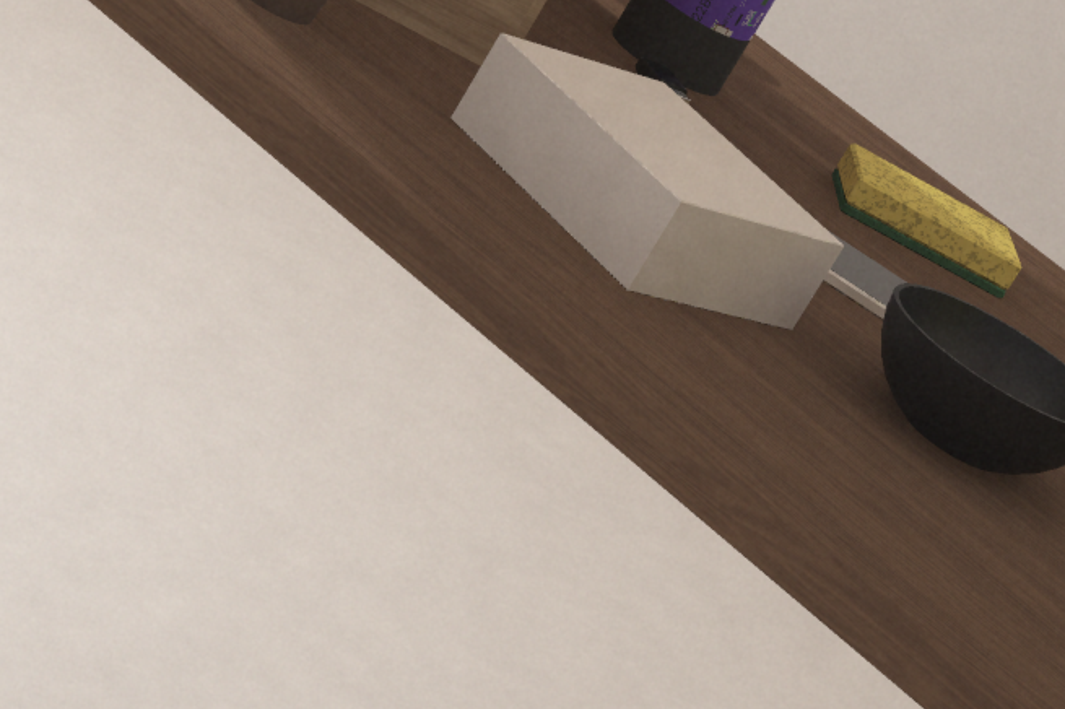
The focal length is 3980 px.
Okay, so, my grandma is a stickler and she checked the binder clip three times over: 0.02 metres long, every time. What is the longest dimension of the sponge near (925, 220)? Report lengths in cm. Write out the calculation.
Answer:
Distance ~ 236.9 cm
Edges: (834, 169), (1018, 272)
Apparent size = sqrt((1018 - 834)**2 + (272 - 169)**2) = 211 px
Real size = distance * apparent size / focal length = 236.9 * 211 / 3980 = 12.6 cm
